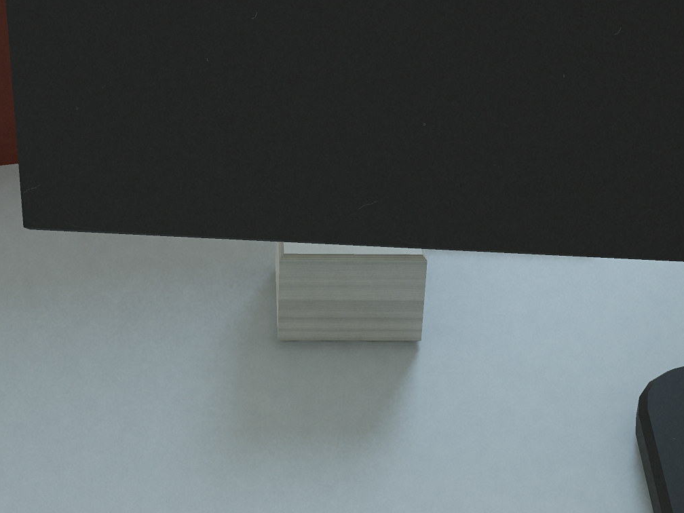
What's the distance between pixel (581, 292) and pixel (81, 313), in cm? 15 centimetres
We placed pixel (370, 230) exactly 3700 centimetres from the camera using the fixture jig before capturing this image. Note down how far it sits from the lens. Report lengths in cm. About 29 centimetres, going by the photo. Is 3700 centimetres a typo?
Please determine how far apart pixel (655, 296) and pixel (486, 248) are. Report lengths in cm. 17.6 centimetres
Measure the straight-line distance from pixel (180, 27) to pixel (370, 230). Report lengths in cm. 5.4 centimetres
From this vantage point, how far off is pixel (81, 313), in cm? 43.3 centimetres
